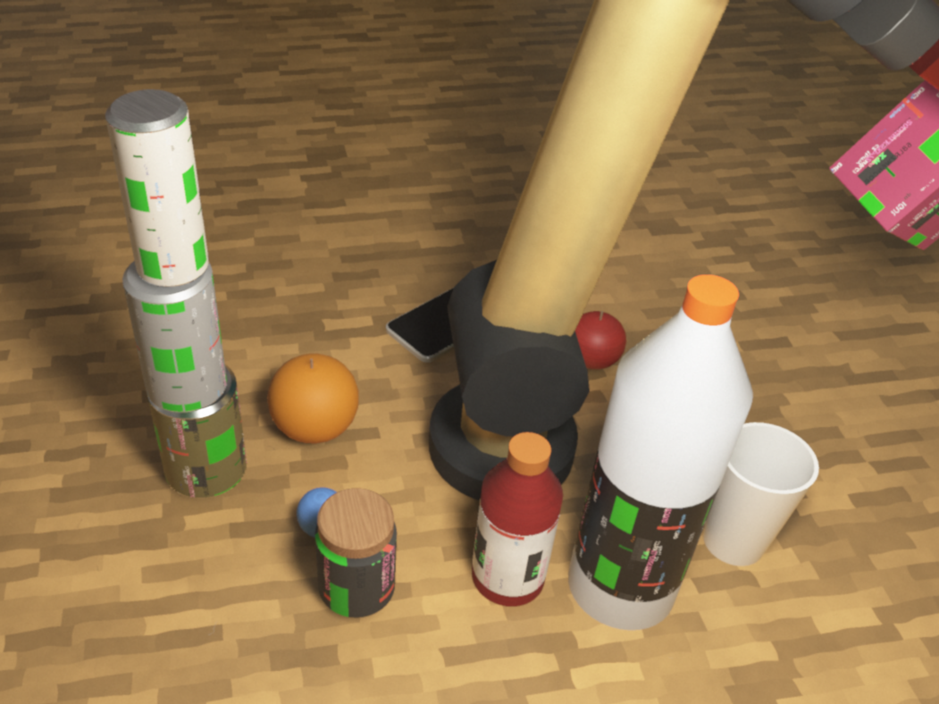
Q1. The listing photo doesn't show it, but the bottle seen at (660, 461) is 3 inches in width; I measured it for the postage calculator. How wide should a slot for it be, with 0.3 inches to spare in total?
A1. It works out to 3.3 inches.

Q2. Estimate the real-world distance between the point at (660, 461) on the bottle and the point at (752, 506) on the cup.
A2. The vector from the point at (660, 461) on the bottle to the point at (752, 506) on the cup has a length of 5.8 inches.

